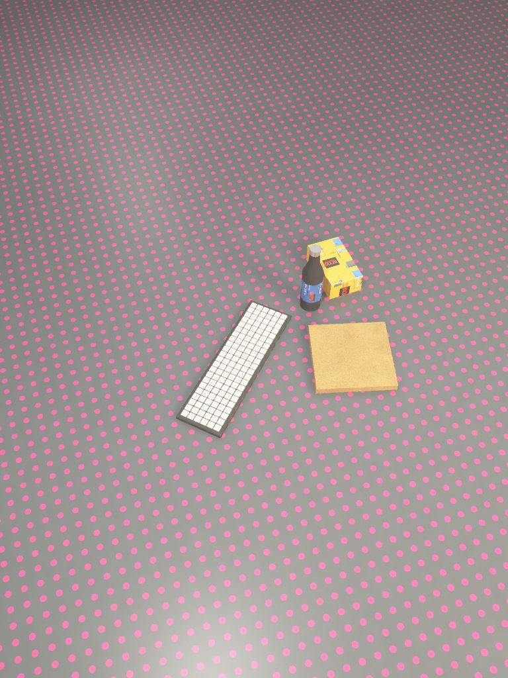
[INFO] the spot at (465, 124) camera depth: 2.53 m
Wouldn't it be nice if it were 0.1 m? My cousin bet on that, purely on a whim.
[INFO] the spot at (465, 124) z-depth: 2.53 m
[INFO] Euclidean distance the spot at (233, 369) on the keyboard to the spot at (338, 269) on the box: 0.44 m
